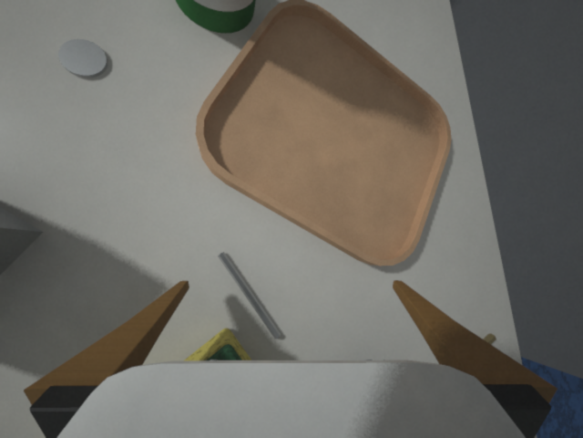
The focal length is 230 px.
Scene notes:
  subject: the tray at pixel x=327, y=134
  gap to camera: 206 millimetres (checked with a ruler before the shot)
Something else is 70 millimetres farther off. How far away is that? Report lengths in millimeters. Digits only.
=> 276
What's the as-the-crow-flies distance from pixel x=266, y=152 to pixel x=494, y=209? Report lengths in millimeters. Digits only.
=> 659
